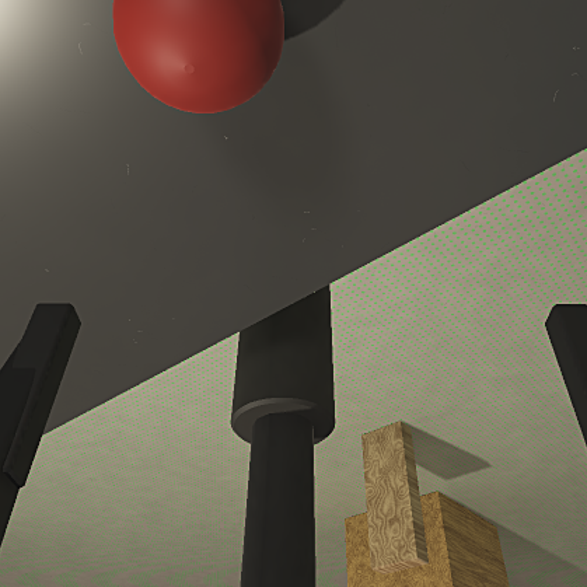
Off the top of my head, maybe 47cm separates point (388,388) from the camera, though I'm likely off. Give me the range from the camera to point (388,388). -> About 188.6cm.
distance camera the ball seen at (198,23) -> Looks like 19.6cm.
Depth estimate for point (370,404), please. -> Roughly 196.1cm from the viewpoint.
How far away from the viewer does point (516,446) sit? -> 218.7cm or so.
